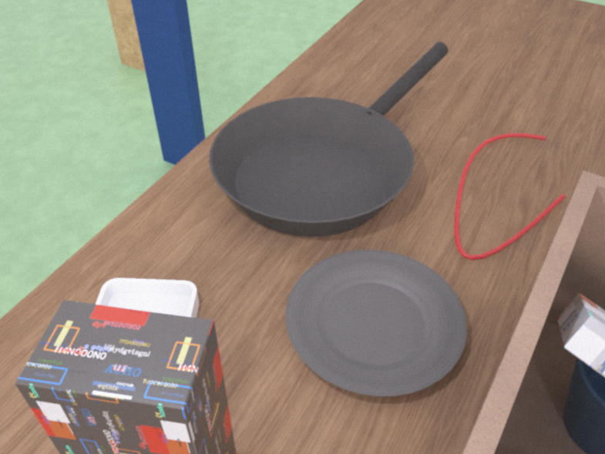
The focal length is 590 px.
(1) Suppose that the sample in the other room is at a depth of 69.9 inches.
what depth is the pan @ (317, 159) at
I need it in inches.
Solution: 29.5
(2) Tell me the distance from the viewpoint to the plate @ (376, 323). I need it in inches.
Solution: 22.3
